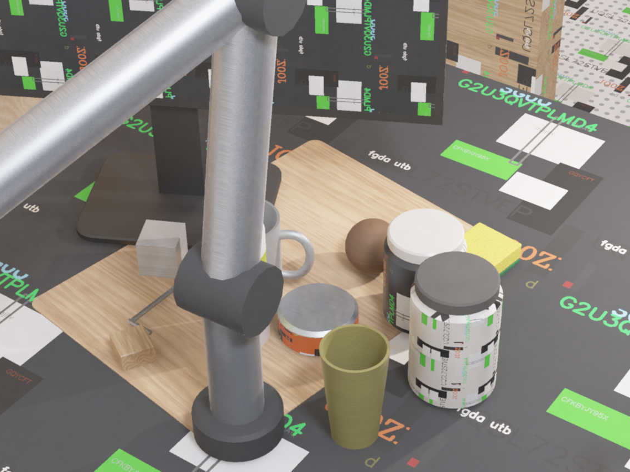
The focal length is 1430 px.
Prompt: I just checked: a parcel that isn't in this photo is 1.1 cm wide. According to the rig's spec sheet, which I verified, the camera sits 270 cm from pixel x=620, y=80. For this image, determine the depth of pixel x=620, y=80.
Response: 270 cm.

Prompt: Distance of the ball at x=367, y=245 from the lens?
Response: 125 cm.

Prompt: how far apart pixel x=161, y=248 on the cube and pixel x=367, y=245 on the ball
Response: 18 cm.

